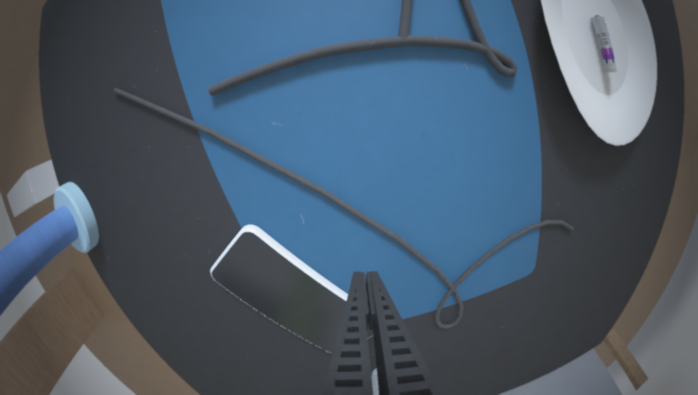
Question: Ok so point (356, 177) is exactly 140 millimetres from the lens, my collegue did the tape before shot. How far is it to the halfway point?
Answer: 70 millimetres

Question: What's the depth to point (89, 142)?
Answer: approx. 128 millimetres

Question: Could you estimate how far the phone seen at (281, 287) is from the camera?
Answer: approx. 164 millimetres

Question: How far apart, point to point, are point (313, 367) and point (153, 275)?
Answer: approx. 183 millimetres

